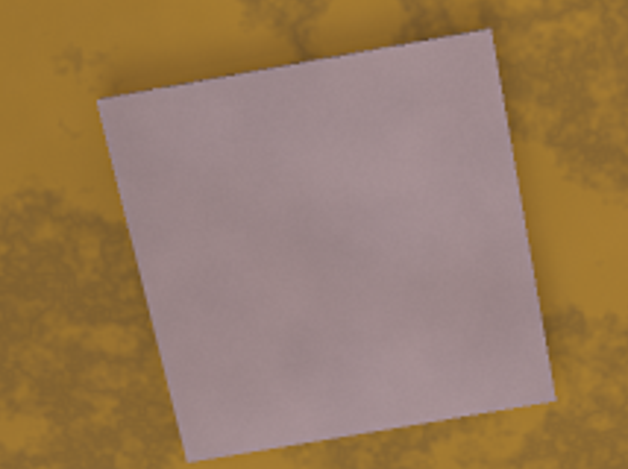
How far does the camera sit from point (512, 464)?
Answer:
0.268 m
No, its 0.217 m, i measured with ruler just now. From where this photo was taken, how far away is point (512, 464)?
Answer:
0.217 m
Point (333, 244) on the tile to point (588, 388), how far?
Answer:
0.059 m
